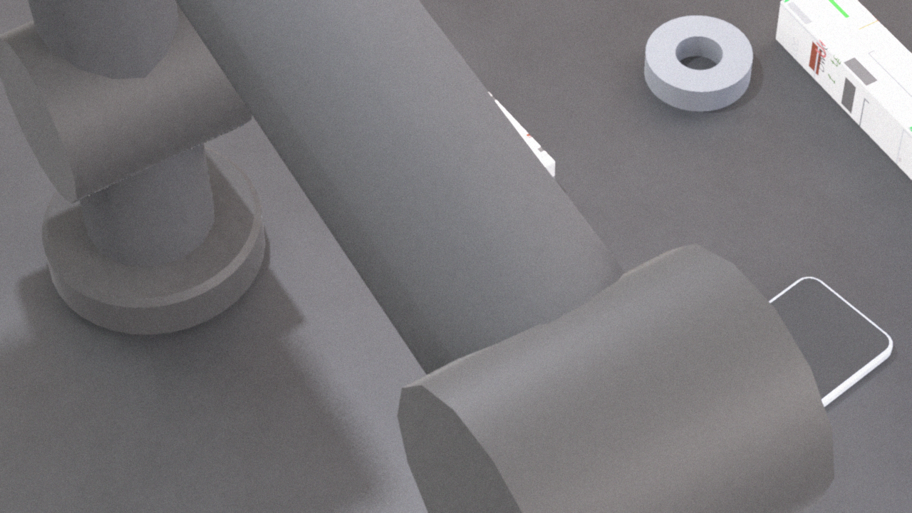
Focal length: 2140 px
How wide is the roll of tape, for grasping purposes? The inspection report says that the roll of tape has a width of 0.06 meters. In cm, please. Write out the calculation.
Actual span ≈ 6.0 cm (your figure)
So the width is 6.0 cm.
